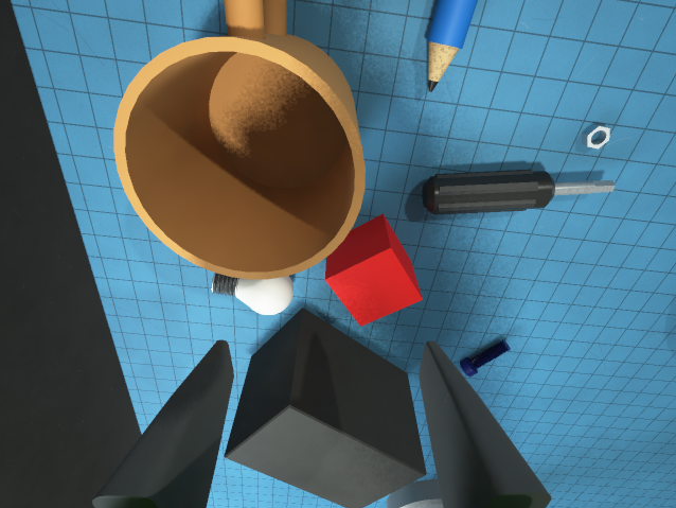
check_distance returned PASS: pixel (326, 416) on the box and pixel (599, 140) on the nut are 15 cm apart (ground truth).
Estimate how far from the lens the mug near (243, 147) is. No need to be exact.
About 14 cm.
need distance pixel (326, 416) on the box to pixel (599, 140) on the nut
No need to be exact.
15 cm.
